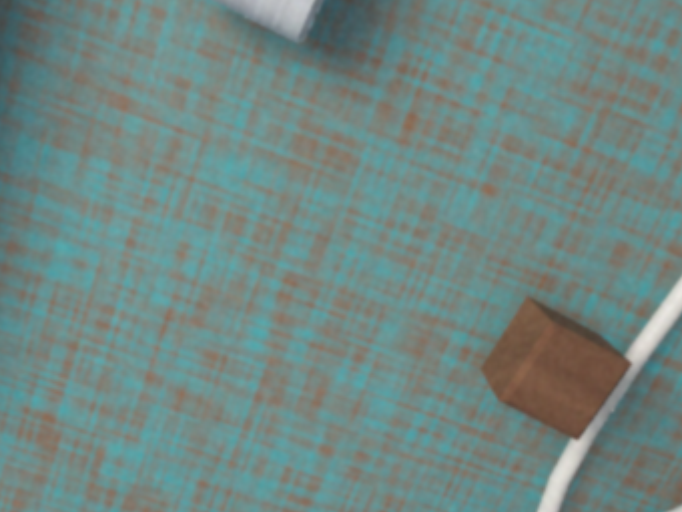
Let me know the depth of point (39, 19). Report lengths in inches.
The z-distance from the camera to point (39, 19) is 6.5 in.

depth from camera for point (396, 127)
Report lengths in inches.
The distance between the lens and point (396, 127) is 6.9 in.

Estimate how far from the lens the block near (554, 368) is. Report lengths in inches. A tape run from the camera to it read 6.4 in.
The block near (554, 368) has a depth from the camera of 6.4 in.

